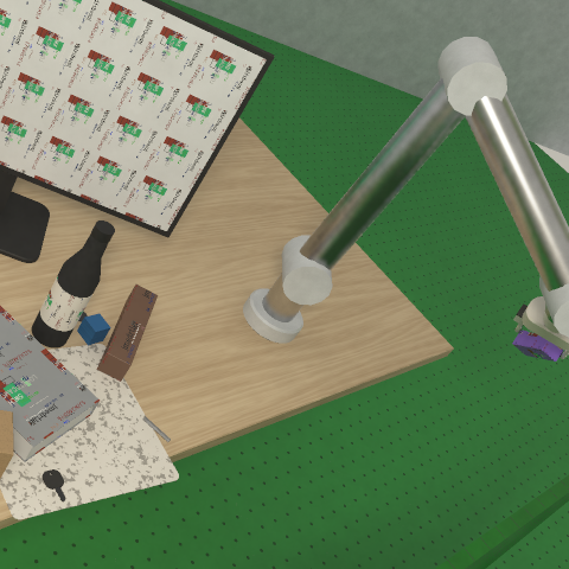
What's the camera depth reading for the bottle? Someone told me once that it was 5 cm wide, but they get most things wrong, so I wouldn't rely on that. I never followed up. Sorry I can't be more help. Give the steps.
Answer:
True size ~ 6.0 cm
Edge pixels: (58, 274), (93, 293)
Apparent size = sqrt((93 - 58)**2 + (293 - 274)**2) = 40 px
Focal length ~ 900 px
Distance = focal length * true size / apparent size = 900 * 6.0 / 40 = 135.0 cm
